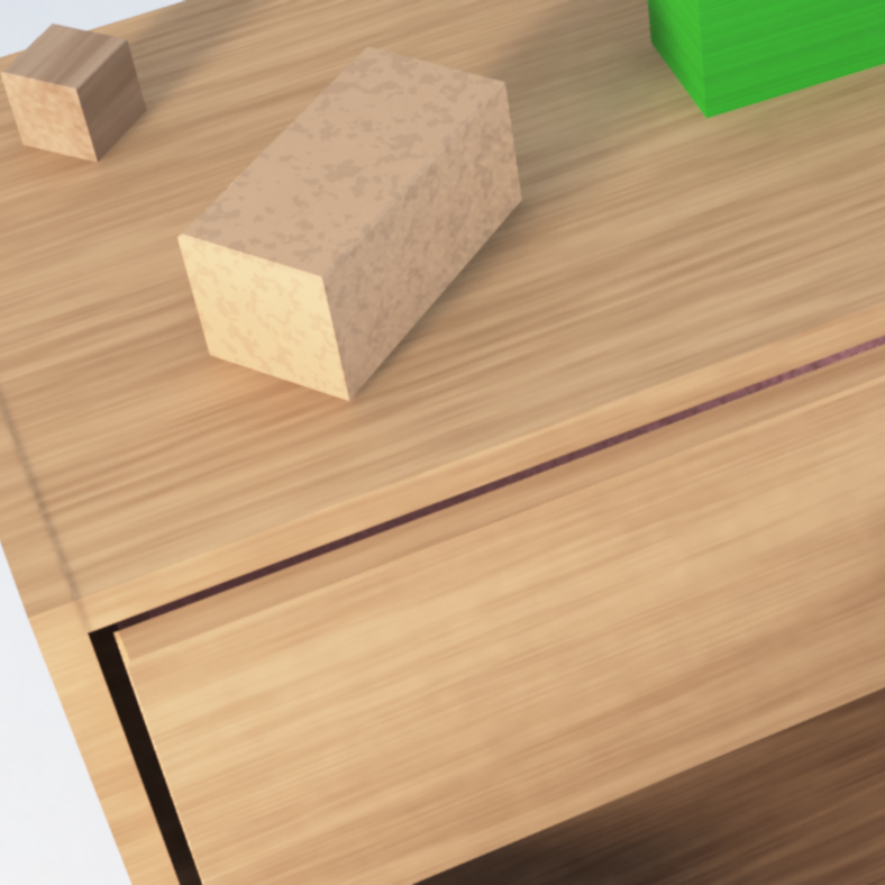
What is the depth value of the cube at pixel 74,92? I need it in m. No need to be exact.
0.63

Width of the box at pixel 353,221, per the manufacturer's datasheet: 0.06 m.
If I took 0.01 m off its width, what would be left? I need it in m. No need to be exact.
0.05

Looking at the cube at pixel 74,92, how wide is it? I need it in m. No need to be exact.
0.04

